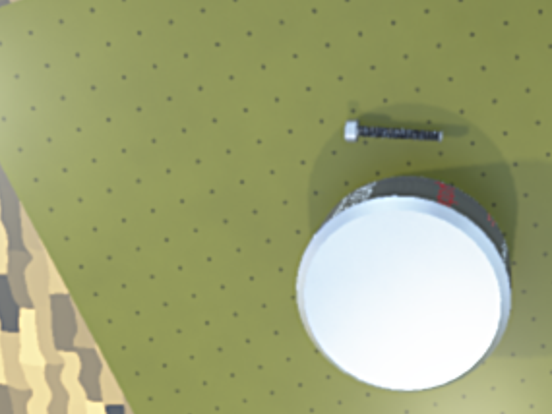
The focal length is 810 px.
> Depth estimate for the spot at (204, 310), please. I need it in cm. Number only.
38.1
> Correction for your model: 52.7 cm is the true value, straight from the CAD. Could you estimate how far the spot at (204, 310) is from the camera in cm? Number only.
52.7
